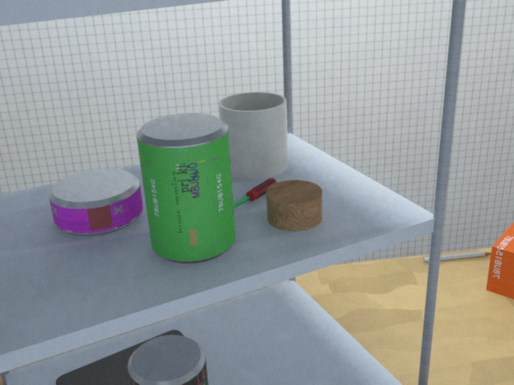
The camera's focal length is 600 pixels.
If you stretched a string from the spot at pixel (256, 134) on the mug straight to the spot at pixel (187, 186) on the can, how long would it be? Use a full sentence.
Between the spot at pixel (256, 134) on the mug and the spot at pixel (187, 186) on the can, the distance is 18 cm.
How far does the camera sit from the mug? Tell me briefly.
The camera is separated from the mug by 63 cm.
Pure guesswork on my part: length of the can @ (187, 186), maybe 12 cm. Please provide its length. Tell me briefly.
The longest visible dimension of the can @ (187, 186) is 13 cm.
